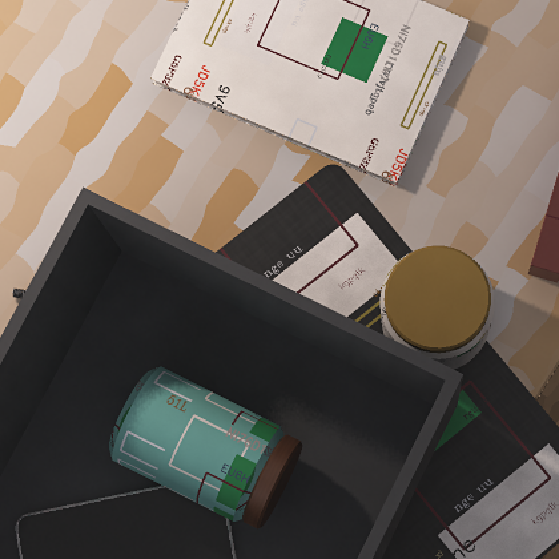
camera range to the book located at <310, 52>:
1.56 metres
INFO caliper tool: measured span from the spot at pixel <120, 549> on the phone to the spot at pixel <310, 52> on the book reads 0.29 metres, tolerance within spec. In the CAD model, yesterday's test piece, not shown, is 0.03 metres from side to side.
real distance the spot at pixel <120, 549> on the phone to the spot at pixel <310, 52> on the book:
0.29 metres
